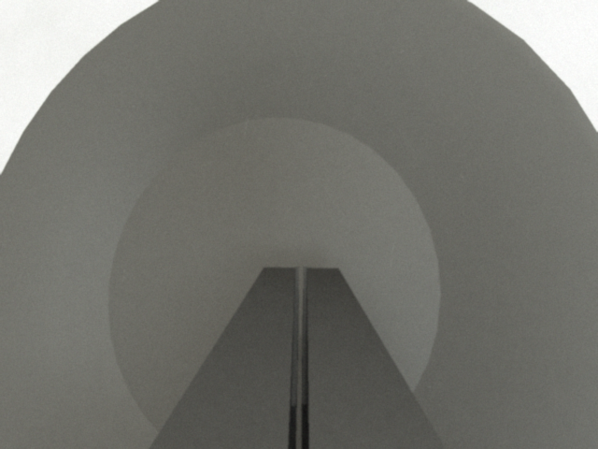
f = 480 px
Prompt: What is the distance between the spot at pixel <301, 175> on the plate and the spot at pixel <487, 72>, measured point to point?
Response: A string stretched from the spot at pixel <301, 175> on the plate to the spot at pixel <487, 72> would measure 5 cm.

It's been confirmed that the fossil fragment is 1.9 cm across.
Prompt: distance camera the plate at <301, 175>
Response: The camera depth at the plate at <301, 175> is 12.6 cm.

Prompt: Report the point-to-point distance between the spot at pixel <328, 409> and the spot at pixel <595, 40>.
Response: The segment joining the spot at pixel <328, 409> and the spot at pixel <595, 40> has a length of 10.7 cm.

